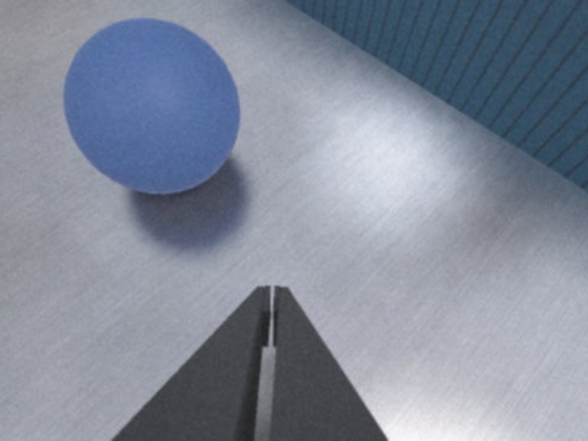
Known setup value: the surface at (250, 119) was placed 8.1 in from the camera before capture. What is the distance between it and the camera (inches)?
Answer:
8.1
